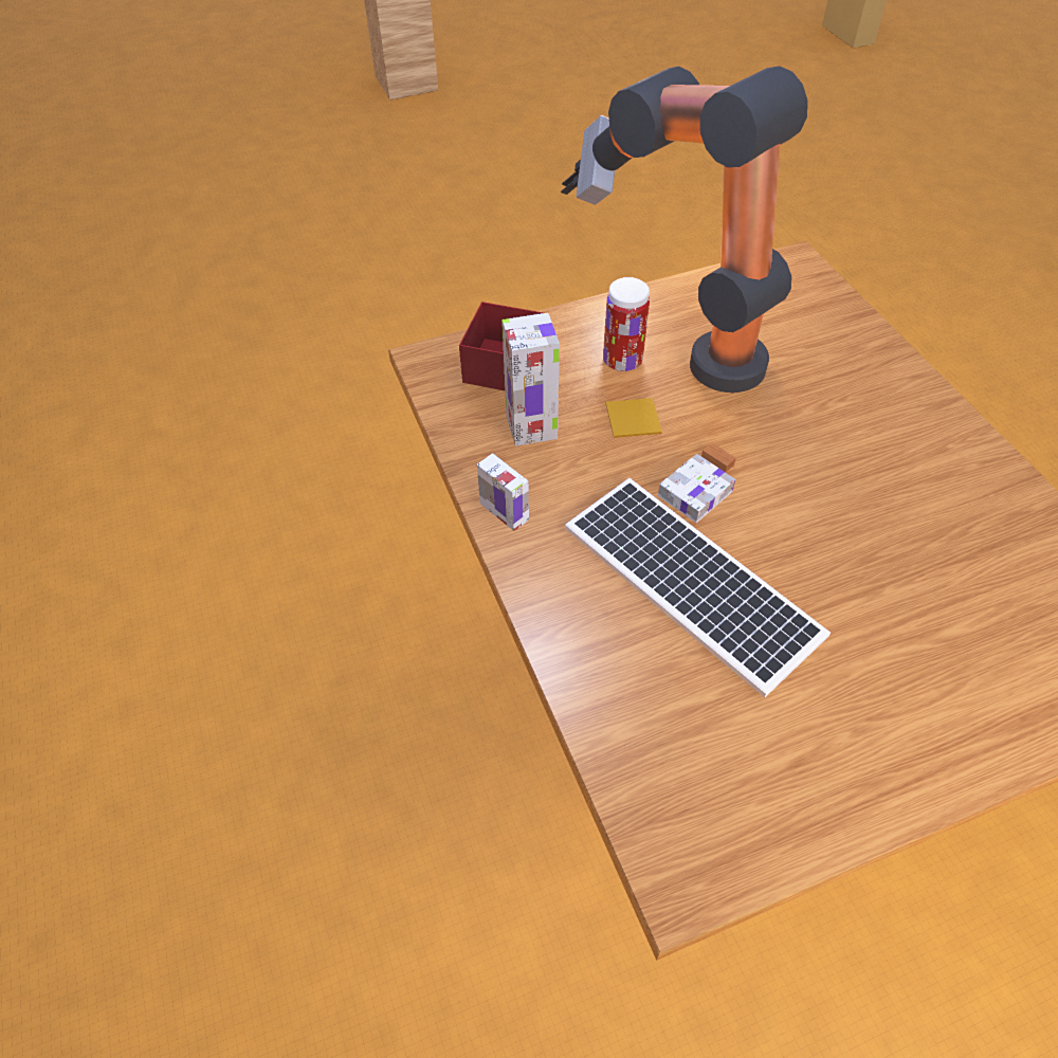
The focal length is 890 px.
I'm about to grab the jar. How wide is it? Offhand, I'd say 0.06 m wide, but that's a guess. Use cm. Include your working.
Depth ≈ 138.7 cm
Edges: (606, 322), (646, 325)
Size in pixels = √((646 − 606)² + (325 − 322)²) = 40 px
Actual size = depth × size in pixels / focal length = 138.7 × 40 / 890 = 6.2 cm
